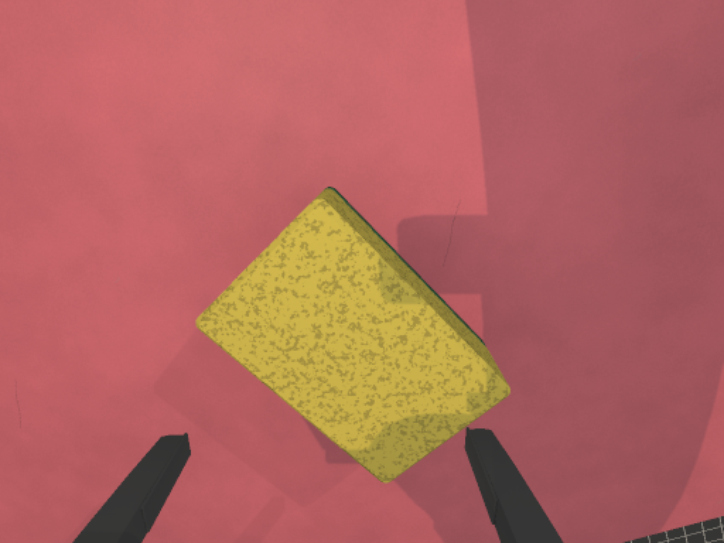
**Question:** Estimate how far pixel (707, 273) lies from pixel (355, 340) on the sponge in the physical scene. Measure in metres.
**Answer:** 0.149

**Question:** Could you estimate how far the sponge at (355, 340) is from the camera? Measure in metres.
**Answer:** 0.132

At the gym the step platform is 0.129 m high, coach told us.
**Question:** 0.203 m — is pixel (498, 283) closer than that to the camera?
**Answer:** yep

